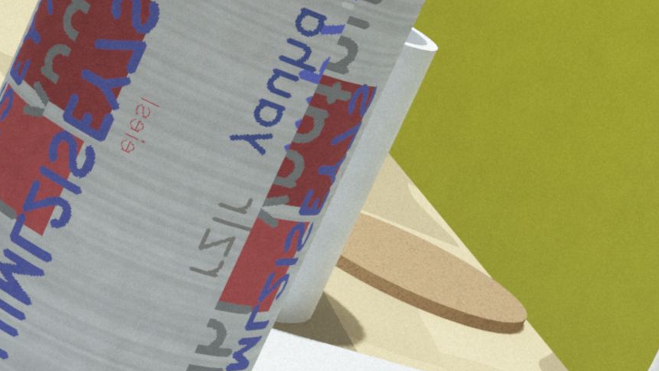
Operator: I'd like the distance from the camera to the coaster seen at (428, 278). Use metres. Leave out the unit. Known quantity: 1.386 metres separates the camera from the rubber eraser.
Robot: 0.706
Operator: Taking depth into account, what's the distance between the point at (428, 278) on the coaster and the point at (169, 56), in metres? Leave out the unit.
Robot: 0.333
